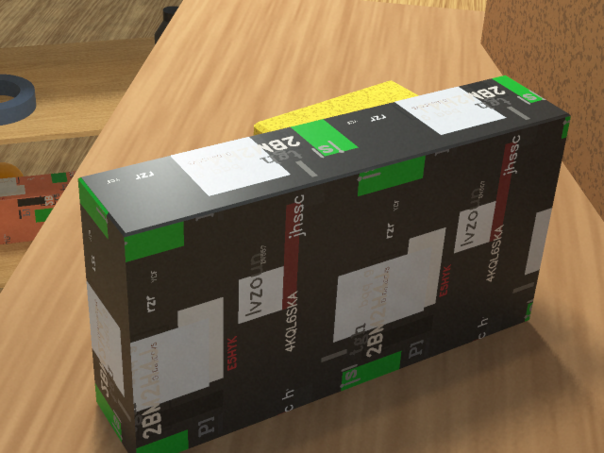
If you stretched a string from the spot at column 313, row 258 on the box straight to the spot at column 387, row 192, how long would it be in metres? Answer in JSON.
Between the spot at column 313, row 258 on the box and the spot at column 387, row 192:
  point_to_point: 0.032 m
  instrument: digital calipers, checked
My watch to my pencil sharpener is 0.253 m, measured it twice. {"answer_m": 0.032}
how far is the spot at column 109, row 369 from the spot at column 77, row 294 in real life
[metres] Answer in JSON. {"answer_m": 0.085}
